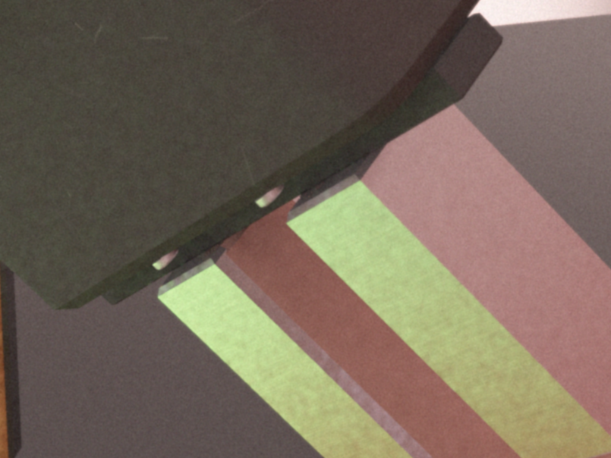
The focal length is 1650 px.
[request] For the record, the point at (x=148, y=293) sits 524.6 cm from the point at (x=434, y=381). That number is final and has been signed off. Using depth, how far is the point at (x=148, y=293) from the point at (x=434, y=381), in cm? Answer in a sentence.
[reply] Between the point at (x=148, y=293) and the point at (x=434, y=381), the distance is 524.6 cm.
